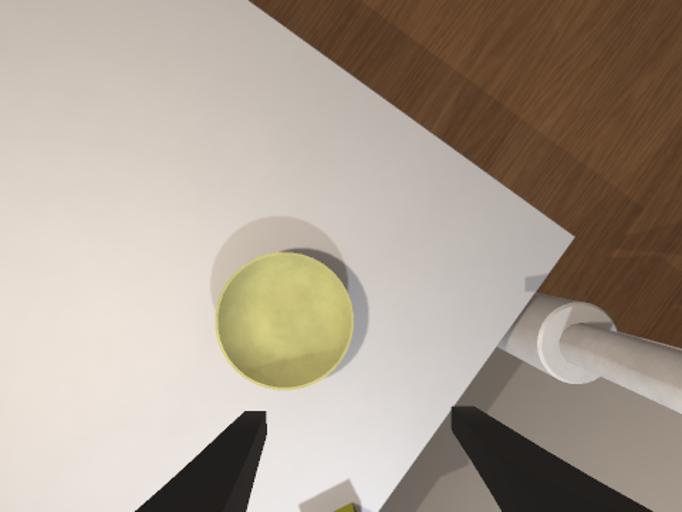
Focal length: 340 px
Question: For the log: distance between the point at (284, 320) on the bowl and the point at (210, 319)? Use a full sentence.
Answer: Going straight from the point at (284, 320) on the bowl to the point at (210, 319) covers 83 mm.

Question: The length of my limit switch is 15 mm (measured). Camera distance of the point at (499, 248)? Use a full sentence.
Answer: The distance between the lens and the point at (499, 248) is 402 mm.

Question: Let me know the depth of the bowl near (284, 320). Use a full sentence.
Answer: The distance from the camera to the bowl near (284, 320) is 379 mm.

